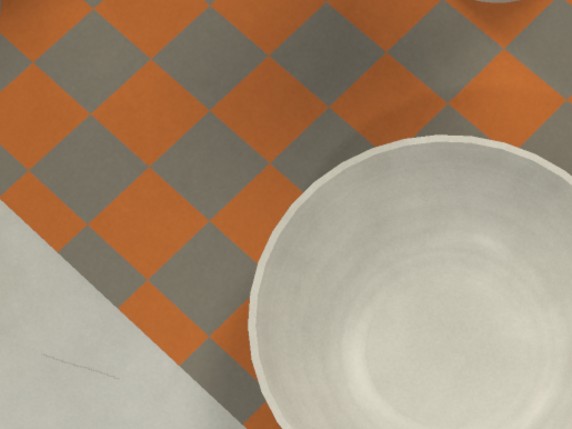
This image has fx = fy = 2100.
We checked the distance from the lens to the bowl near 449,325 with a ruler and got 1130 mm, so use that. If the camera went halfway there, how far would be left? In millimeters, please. That comes to 565 mm.
